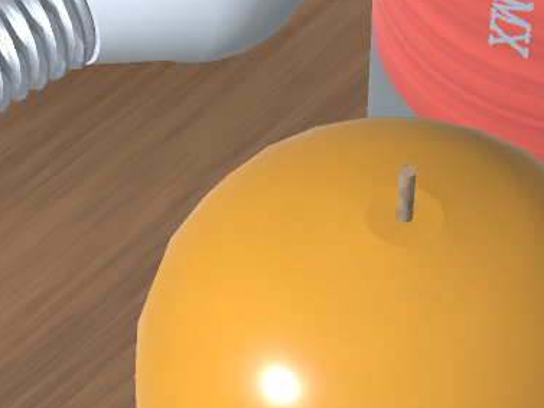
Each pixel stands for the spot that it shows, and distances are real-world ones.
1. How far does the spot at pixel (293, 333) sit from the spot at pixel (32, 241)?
0.113 m
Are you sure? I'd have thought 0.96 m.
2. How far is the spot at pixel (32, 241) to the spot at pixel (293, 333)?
0.113 m
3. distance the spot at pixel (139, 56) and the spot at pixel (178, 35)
0.009 m
